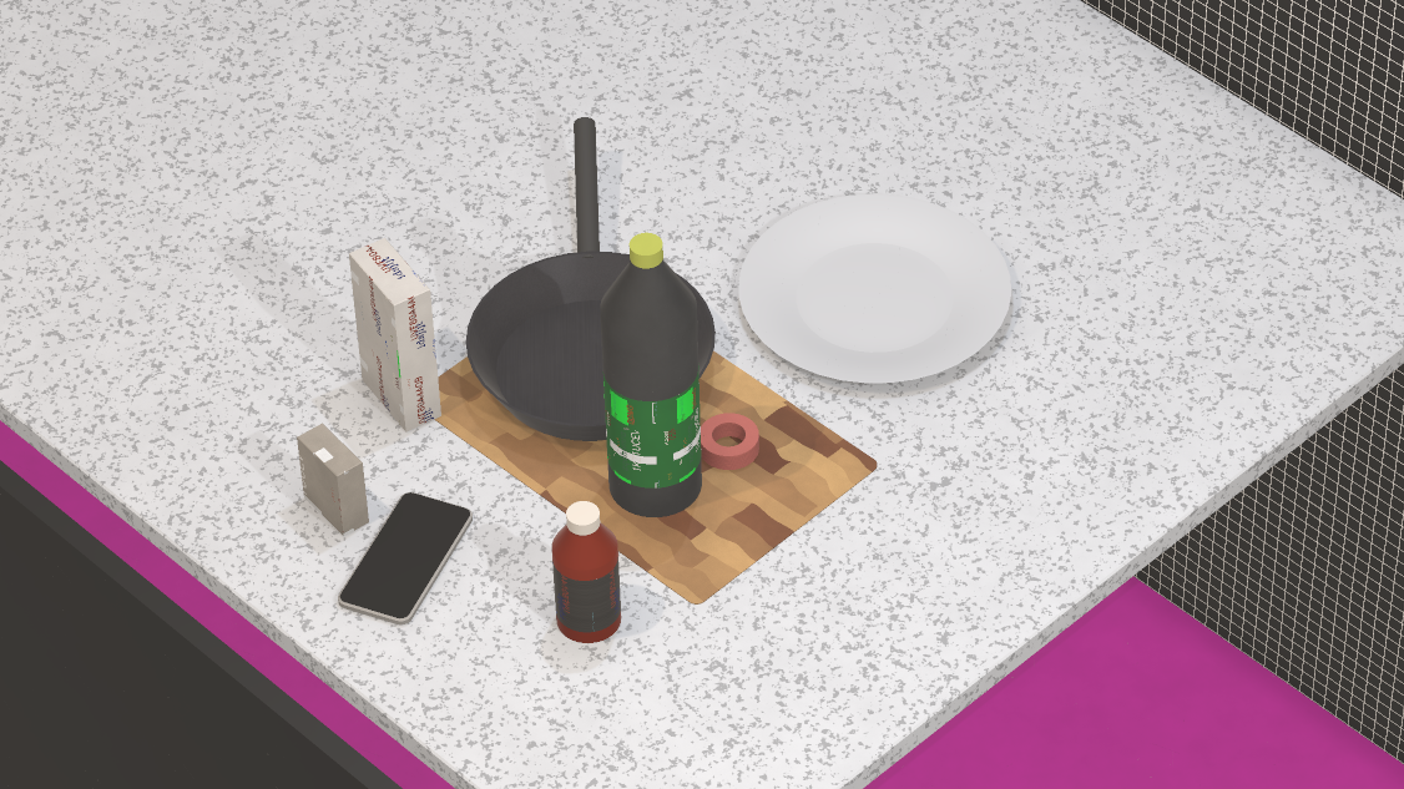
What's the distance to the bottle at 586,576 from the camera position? ~400 cm
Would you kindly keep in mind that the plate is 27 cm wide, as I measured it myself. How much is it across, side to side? 27 cm
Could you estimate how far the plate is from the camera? ~444 cm
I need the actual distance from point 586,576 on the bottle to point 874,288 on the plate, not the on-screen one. ~55 cm
